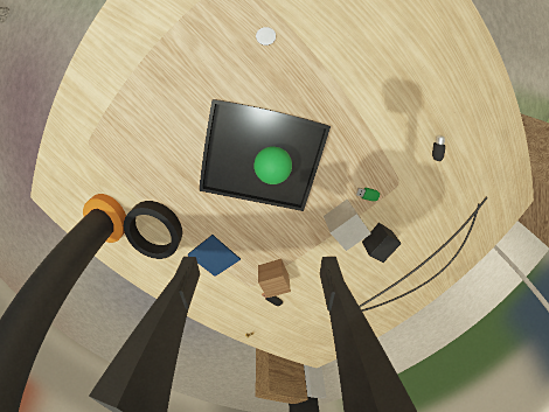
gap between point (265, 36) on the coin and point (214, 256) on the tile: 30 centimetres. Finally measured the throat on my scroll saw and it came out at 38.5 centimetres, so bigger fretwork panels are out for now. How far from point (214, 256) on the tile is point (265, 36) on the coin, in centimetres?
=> It comes to 30 centimetres.
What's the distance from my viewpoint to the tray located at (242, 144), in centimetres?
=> Depth: 26.6 centimetres.
